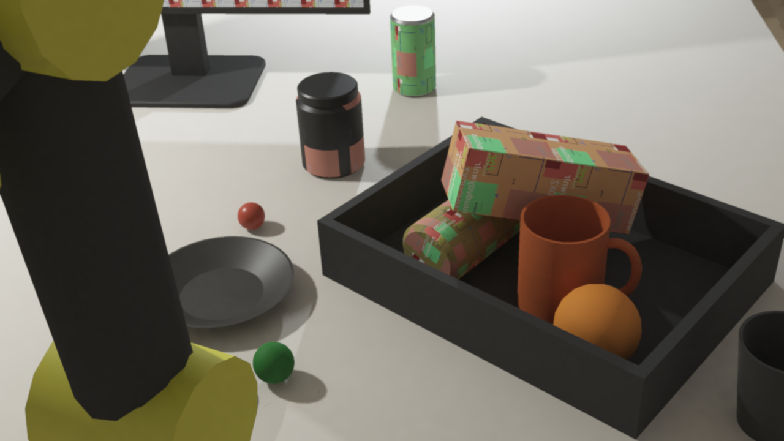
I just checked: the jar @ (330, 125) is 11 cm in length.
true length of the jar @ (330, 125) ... 11 cm.
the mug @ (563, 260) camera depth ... 78 cm.
